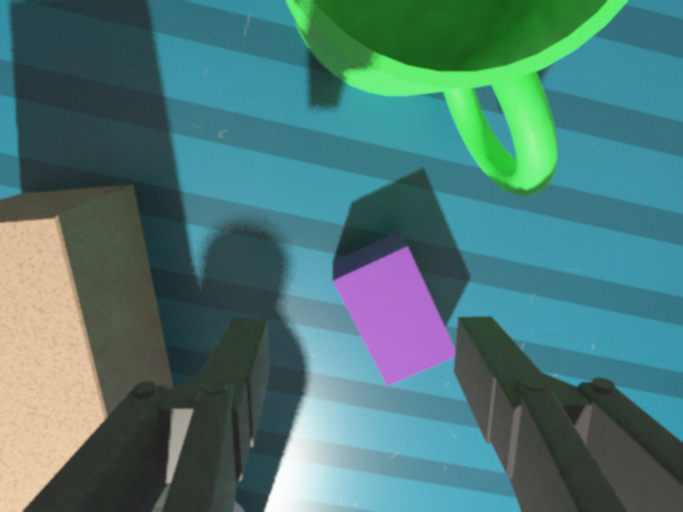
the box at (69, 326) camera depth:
0.157 meters
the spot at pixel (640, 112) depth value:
0.202 meters
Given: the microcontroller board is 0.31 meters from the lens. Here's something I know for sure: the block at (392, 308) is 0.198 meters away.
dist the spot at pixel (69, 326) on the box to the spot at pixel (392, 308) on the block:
0.112 meters
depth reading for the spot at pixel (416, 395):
0.237 meters
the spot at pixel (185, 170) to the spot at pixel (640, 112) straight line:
0.185 meters
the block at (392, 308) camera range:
0.198 meters
